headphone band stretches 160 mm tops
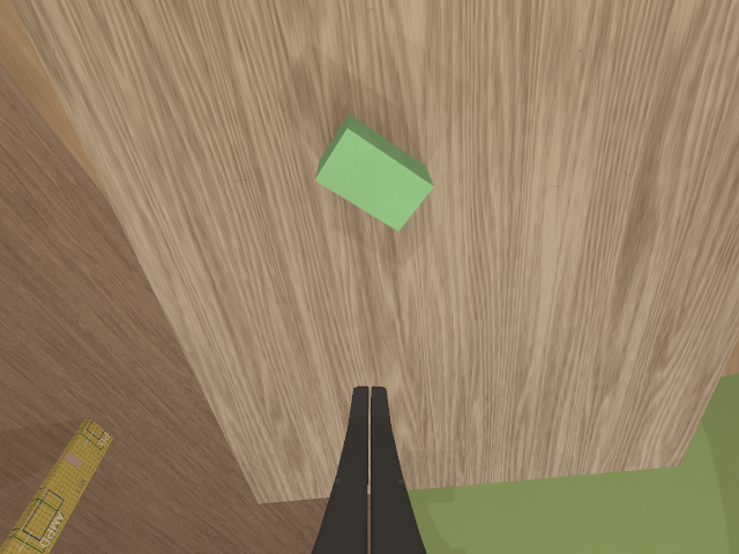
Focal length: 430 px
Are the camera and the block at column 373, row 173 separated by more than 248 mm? No
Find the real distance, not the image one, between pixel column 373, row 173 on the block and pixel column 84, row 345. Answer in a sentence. It's about 1684 mm.
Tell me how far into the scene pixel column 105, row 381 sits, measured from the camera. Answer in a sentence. It's about 1622 mm away.
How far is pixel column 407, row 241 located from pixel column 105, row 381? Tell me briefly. approx 1747 mm
